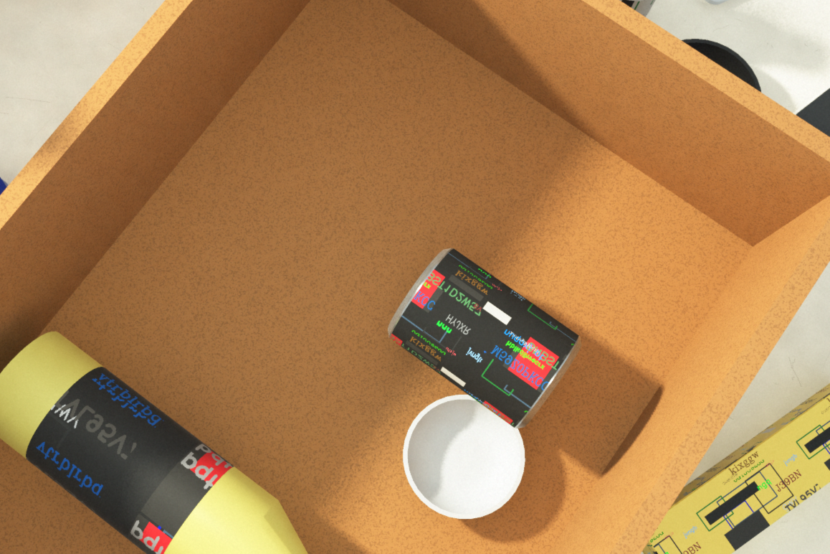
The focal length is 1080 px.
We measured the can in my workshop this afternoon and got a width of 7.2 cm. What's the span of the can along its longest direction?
10.8 cm
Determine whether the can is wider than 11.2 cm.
no
